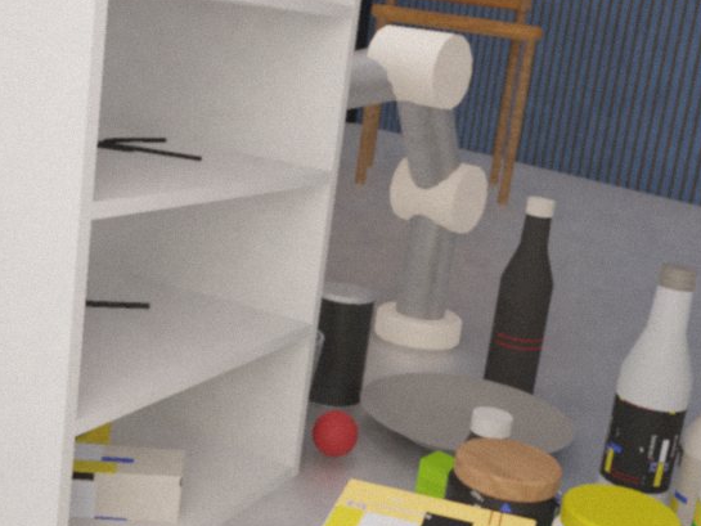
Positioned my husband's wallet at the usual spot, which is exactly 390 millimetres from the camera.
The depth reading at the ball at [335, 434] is 900 millimetres.
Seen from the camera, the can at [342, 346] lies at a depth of 1017 millimetres.
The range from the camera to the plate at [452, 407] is 1080 millimetres.
